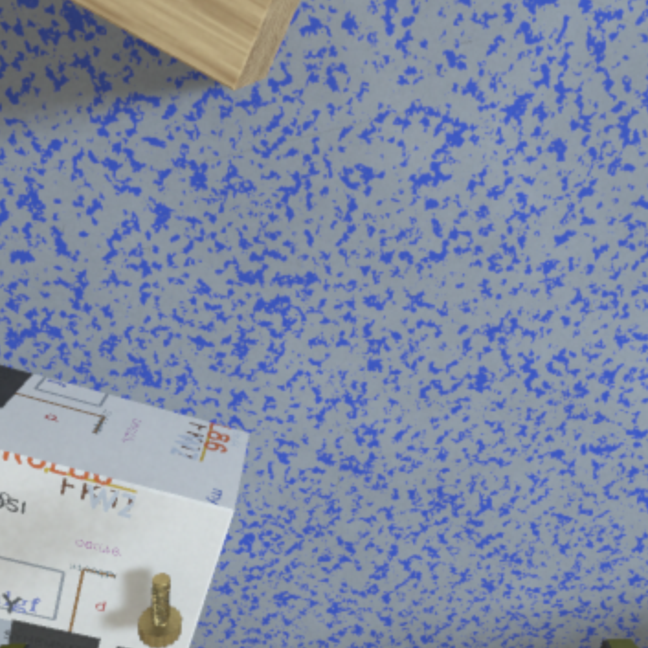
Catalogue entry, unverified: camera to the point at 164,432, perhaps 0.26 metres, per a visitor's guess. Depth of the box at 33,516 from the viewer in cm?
20.4 cm
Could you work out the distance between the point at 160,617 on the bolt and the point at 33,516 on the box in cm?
5.2 cm
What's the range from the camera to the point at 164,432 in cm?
23 cm
